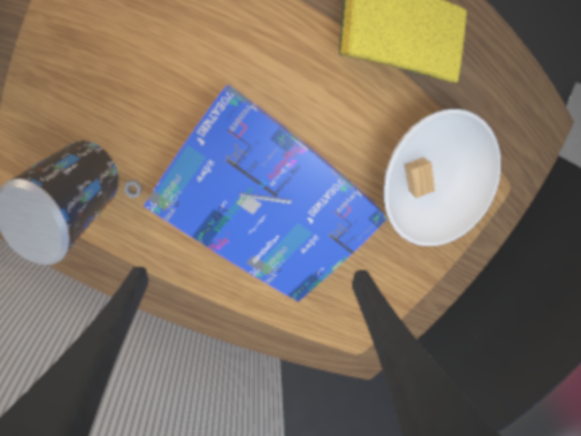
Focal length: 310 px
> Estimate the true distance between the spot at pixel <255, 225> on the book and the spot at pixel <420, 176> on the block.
163 millimetres
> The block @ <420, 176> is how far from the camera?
280 millimetres
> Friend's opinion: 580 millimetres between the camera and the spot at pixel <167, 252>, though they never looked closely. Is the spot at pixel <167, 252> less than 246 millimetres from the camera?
No
